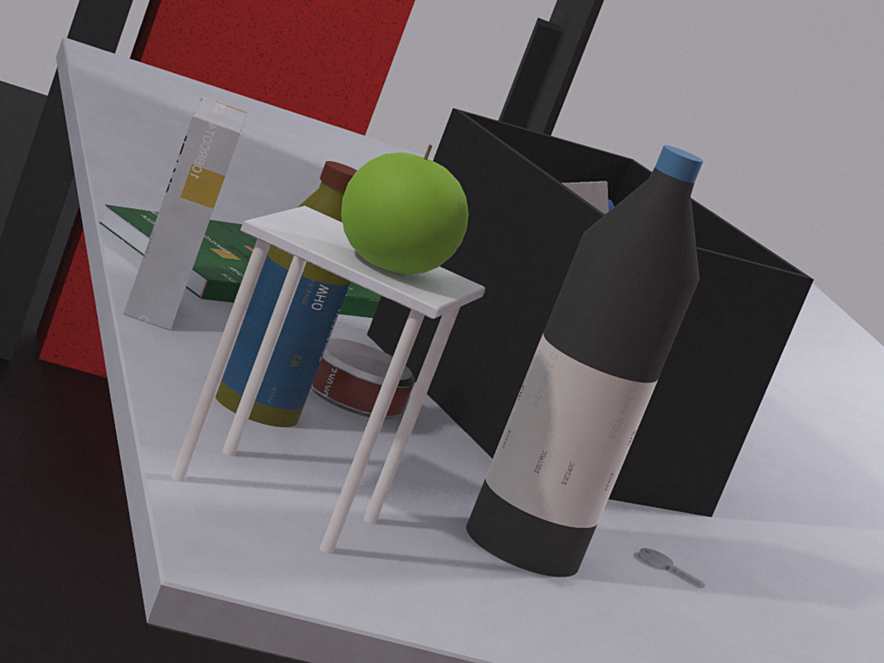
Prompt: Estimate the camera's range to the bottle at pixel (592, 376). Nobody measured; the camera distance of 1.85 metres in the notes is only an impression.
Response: ~1.53 metres

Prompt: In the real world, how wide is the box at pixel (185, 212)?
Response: ~0.04 metres

